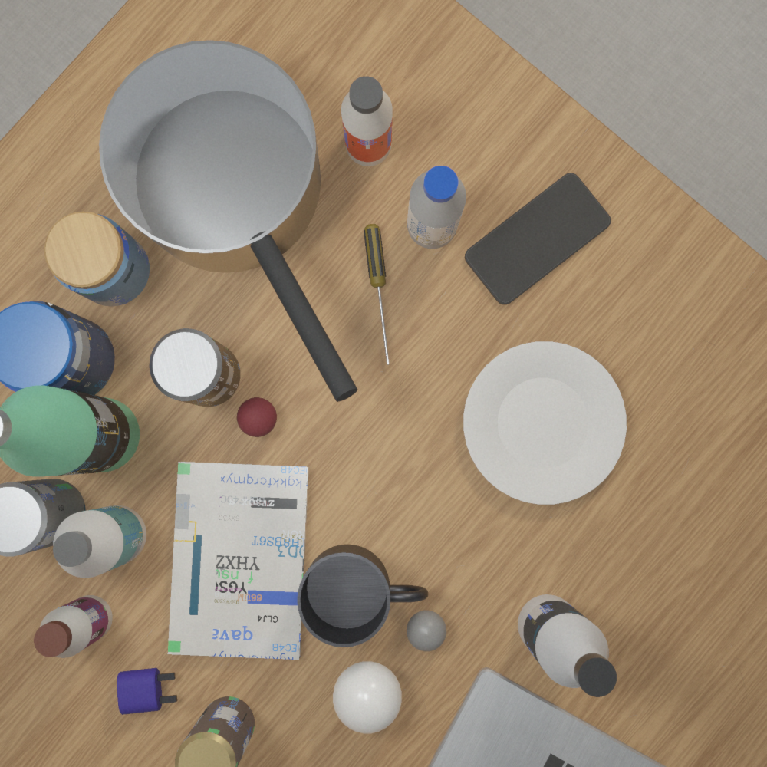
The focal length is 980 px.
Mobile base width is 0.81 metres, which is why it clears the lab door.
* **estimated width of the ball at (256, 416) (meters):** 0.04
